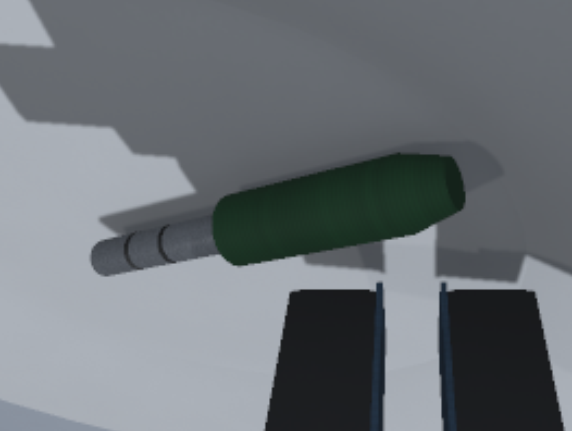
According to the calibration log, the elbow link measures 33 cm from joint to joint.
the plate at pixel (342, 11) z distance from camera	6 cm
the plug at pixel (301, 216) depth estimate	8 cm
